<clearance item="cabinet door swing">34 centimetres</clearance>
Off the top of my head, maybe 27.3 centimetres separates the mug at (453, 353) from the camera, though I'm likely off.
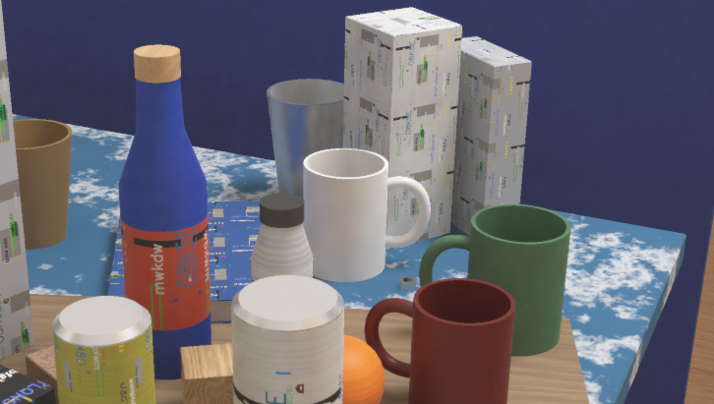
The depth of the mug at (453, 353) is 75.7 centimetres.
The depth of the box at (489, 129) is 101.5 centimetres.
